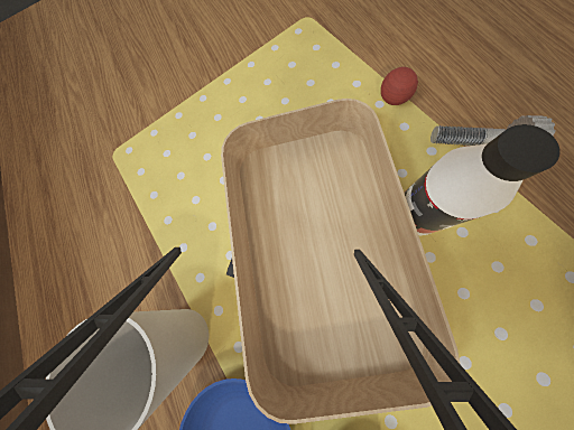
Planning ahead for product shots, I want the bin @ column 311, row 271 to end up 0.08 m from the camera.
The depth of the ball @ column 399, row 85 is 0.26 m.
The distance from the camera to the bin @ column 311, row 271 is 0.26 m.
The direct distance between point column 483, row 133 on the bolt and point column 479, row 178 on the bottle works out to 0.15 m.
